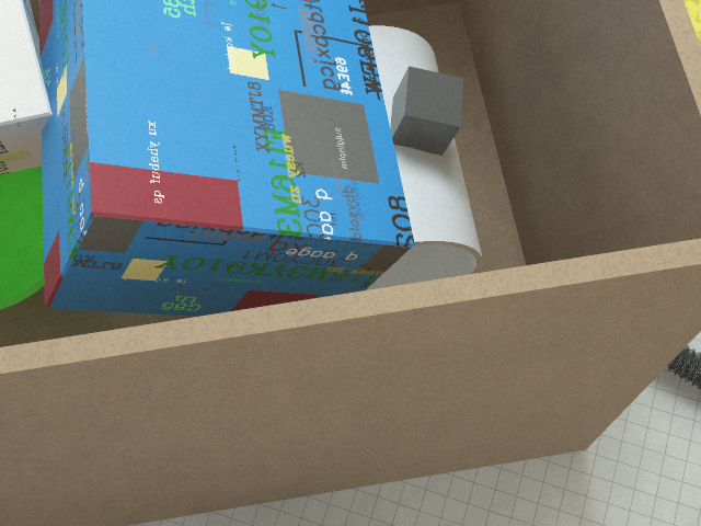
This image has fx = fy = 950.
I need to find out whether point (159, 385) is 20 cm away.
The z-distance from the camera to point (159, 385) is 24.5 cm.
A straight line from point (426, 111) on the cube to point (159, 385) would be 18.9 cm long.
